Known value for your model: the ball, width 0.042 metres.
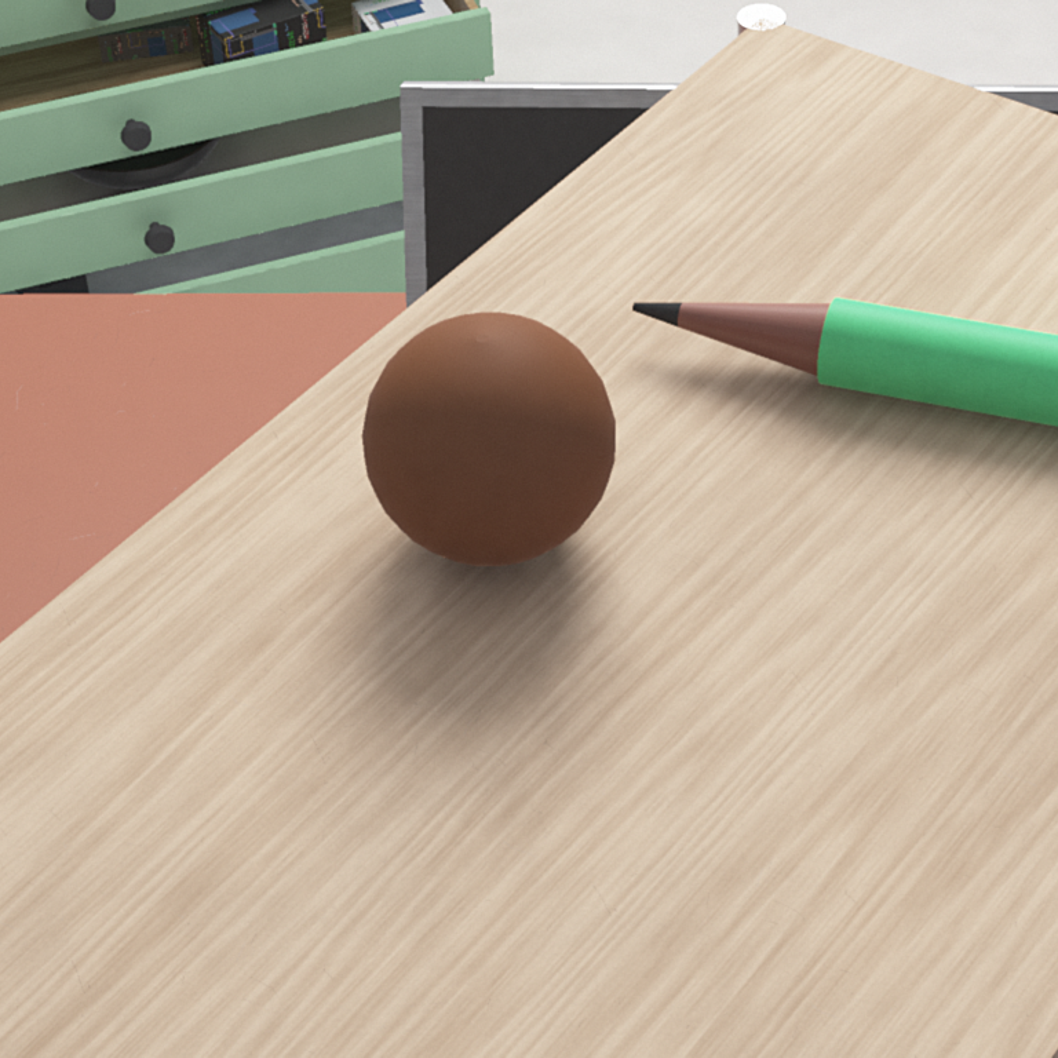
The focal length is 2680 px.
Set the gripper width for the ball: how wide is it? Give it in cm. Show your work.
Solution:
Real size = 4.2 cm (from the question)
Answer: 4.2 cm
